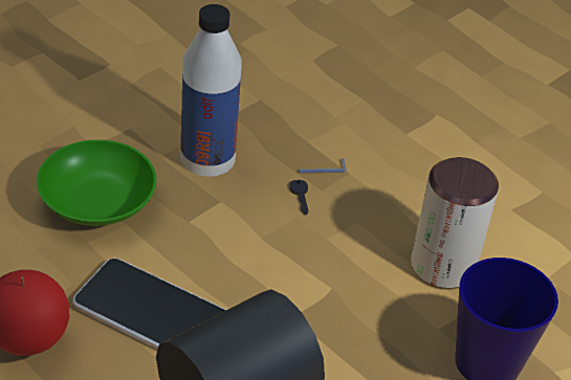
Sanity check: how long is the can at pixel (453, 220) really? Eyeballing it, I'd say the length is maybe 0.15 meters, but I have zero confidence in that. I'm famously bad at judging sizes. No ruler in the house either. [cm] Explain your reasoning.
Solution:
Depth ≈ 124.7 cm
Edge pixels: (435, 286), (469, 158)
Size in pixels = √((469 - 435)² + (286 - 158)²) = 132 px
Focal length ≈ 1290 px
Real size = depth · size in pixels / focal length = 124.7 · 132 / 1290 = 12.8 cm
